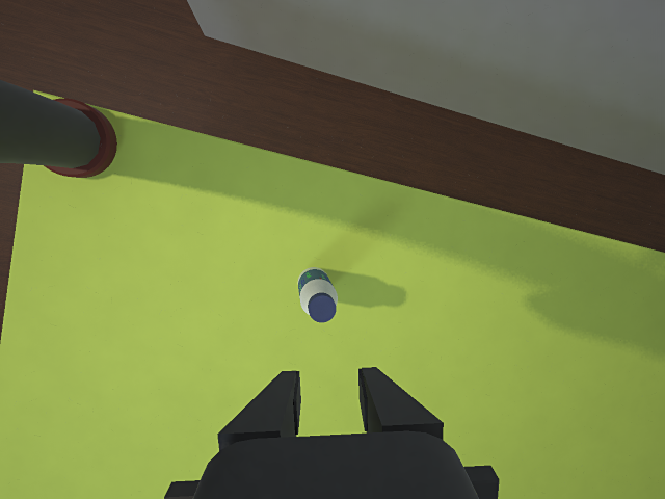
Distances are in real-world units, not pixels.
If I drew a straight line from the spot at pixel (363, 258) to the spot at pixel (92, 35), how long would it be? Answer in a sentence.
From the spot at pixel (363, 258) to the spot at pixel (92, 35) it is 105.7 centimeters.
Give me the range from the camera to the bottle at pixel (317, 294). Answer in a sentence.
Seen from the camera, the bottle at pixel (317, 294) lies at a depth of 37.8 centimeters.
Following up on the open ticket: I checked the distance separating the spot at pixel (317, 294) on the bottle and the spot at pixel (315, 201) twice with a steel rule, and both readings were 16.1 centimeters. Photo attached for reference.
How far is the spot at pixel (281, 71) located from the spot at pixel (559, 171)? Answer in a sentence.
The Euclidean distance from the spot at pixel (281, 71) to the spot at pixel (559, 171) measures 106.2 centimeters.
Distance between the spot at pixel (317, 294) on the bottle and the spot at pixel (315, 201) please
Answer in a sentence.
In the real scene, the spot at pixel (317, 294) on the bottle and the spot at pixel (315, 201) are separated by 16.1 centimeters, point to point.
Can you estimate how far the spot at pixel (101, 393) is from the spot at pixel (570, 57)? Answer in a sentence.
The straight-line distance between the spot at pixel (570, 57) and the spot at pixel (101, 393) is 106.8 centimeters.
